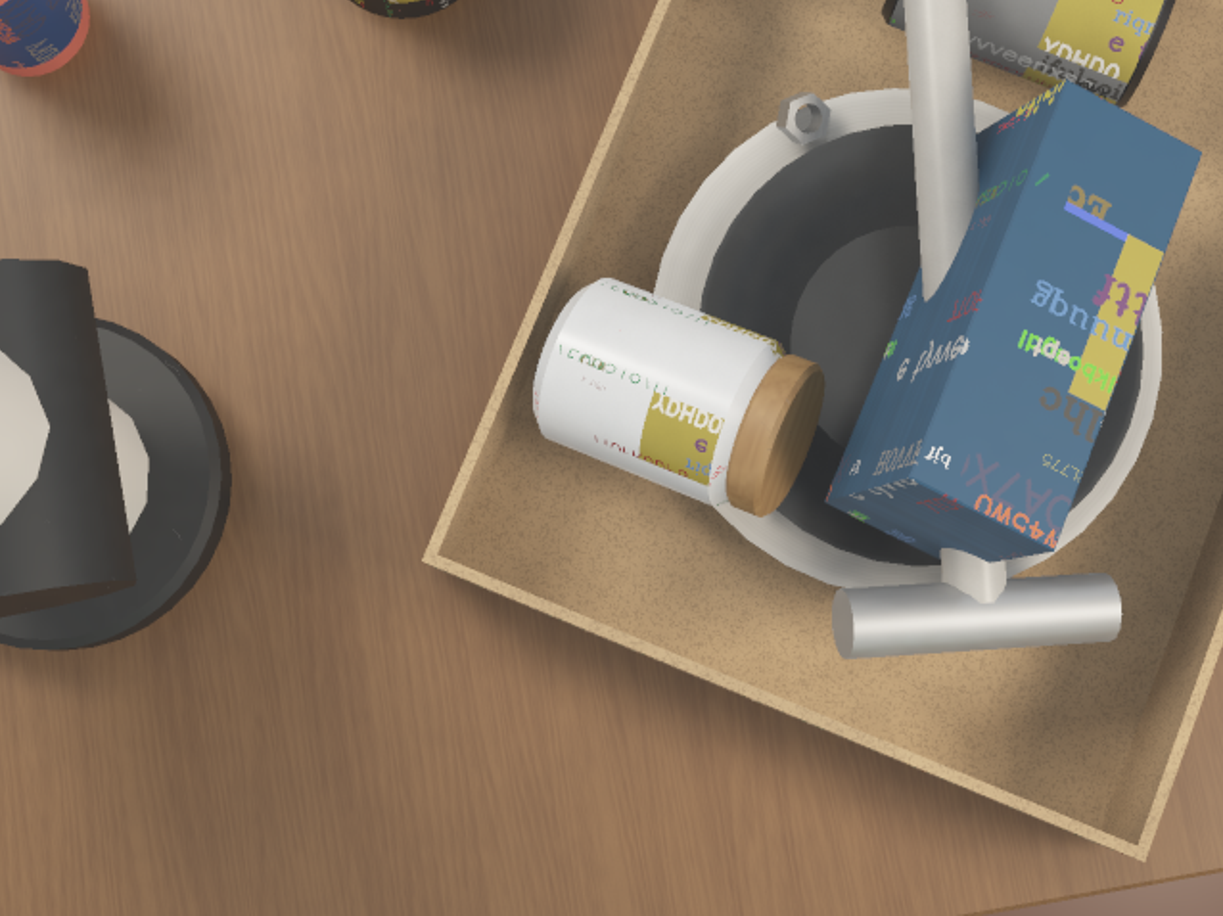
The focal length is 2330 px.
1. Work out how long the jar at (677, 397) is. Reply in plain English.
It's about 11.3 centimeters long.
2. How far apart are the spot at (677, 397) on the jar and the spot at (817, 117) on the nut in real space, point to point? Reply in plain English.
Straight line: 15.8 centimeters.
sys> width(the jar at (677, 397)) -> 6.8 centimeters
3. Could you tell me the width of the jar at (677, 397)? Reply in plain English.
The stated value is 6.8 centimeters.
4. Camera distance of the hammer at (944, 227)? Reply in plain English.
It's 91.3 centimeters away.
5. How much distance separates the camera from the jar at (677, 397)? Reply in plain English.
The depth is 89.3 centimeters.
